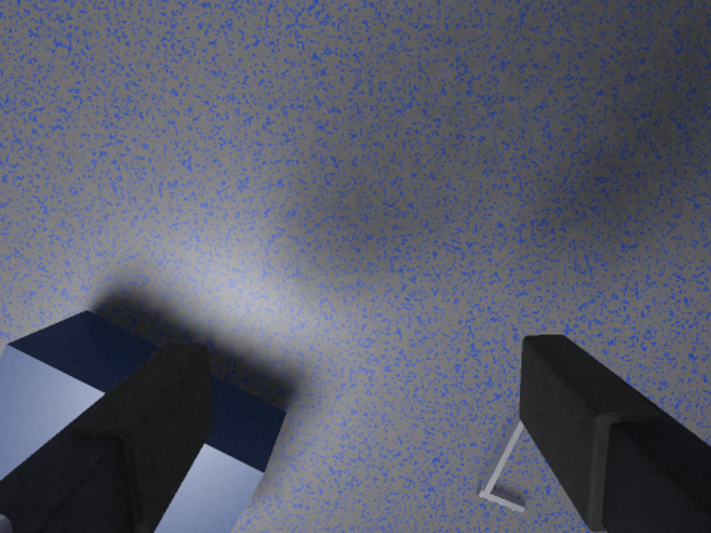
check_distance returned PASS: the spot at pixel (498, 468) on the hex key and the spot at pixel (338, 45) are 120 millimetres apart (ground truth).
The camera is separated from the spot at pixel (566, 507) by 140 millimetres.
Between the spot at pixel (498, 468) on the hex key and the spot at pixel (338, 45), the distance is 120 millimetres.
